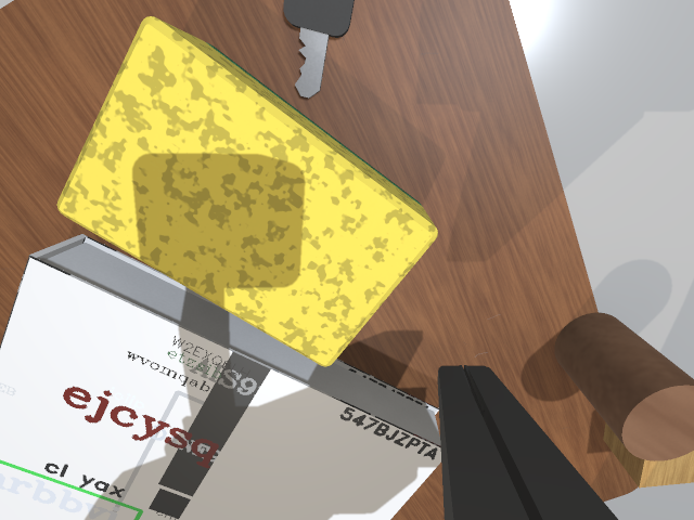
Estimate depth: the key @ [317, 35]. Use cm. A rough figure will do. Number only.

12

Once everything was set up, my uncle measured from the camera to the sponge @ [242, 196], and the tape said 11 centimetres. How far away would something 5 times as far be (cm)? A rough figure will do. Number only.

55

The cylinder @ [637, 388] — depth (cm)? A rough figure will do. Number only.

12

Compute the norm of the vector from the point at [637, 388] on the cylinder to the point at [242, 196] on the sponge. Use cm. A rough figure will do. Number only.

14

